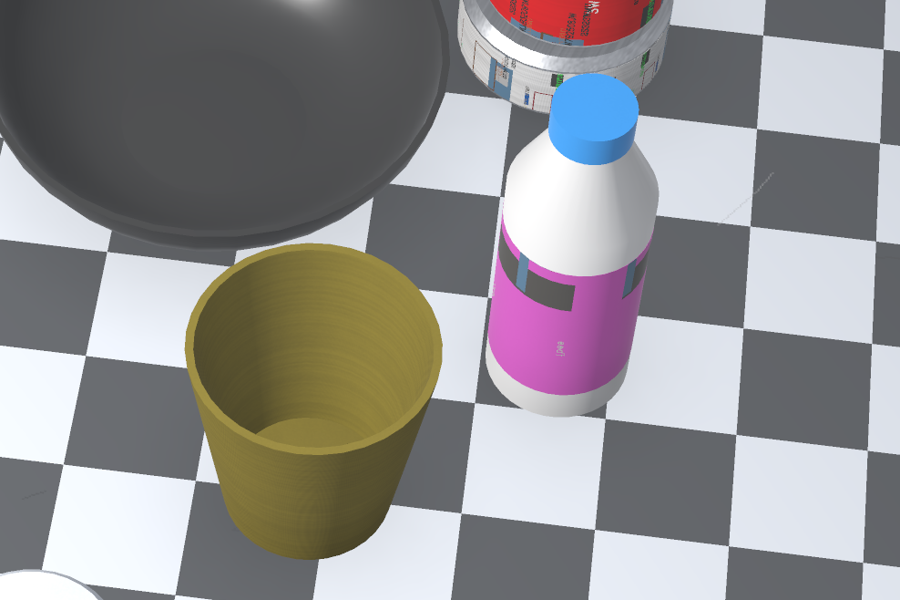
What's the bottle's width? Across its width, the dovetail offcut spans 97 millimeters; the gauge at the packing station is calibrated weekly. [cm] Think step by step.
Distance from the camera ≈ 115.1 cm
Edges: (499, 235), (648, 255)
Size in the image = √((648 − 499)² + (255 − 235)²) = 150 px
Focal length ≈ 3230 px
Physical size = distance from the camera × size in the image / focal length = 115.1 × 150 / 3230 = 5.3 cm
